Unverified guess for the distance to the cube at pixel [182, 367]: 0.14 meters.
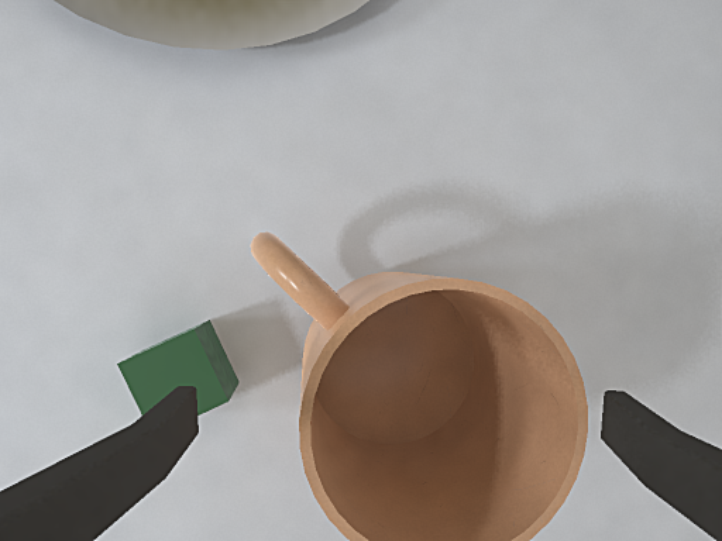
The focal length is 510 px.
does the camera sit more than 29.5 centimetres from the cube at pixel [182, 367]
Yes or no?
No
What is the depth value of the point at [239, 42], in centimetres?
20.7 centimetres
